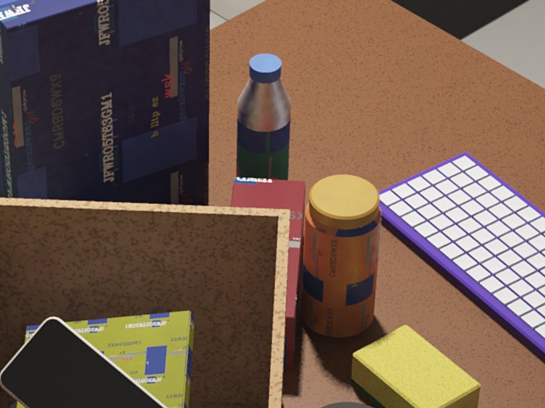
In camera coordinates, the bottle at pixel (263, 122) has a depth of 2.01 metres.
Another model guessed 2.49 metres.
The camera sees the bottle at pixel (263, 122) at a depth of 2.01 metres.
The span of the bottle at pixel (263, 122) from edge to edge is 0.05 metres.
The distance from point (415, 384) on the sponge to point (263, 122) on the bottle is 0.32 metres.
